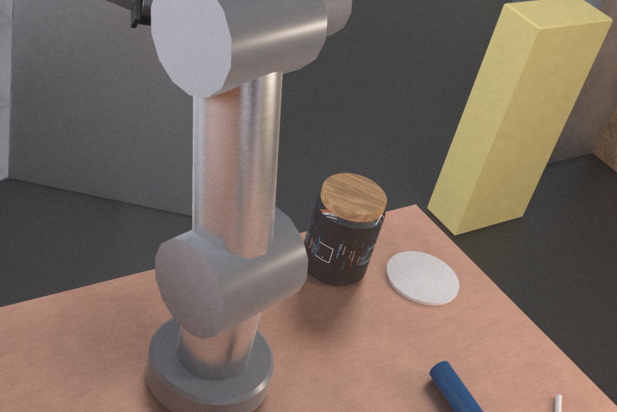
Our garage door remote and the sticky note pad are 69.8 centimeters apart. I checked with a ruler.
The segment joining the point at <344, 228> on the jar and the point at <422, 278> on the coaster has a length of 15.3 centimeters.
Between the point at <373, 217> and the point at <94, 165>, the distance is 118.3 centimeters.
